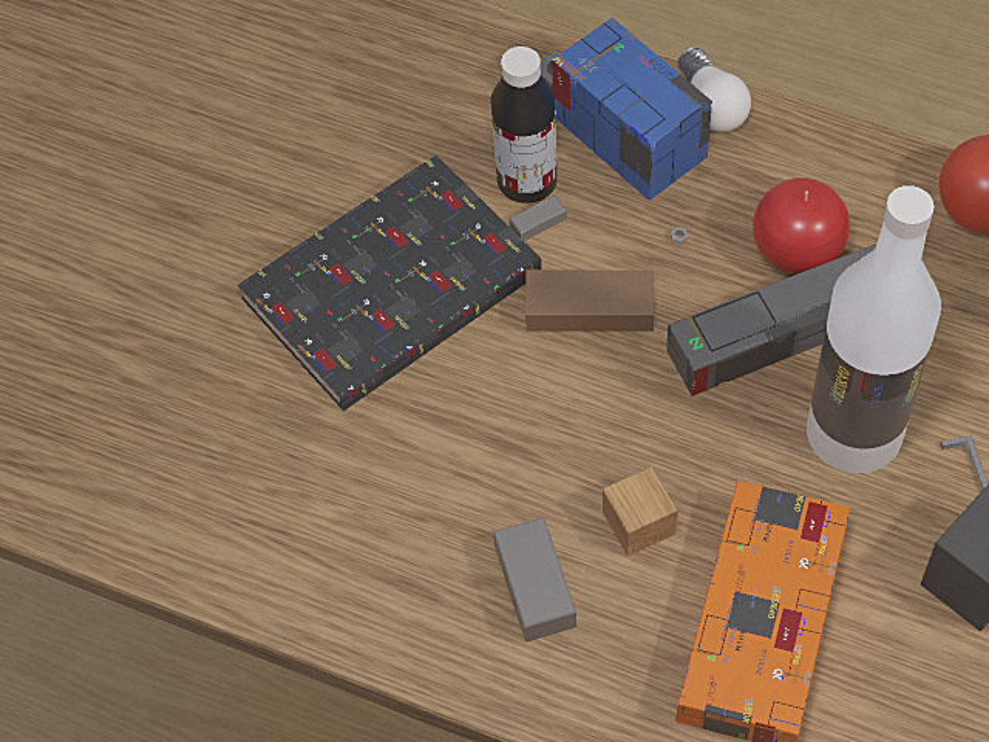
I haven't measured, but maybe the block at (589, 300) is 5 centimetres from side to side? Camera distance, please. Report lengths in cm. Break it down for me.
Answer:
True size ~ 4.8 cm
Opposite edges: (589, 271), (589, 330)
Size in pixels = 330 - 271 = 59 px
Focal length ~ 1860 px
Distance from the camera = focal length * true size / size in pixels = 1860 * 4.8 / 59 = 151.3 cm
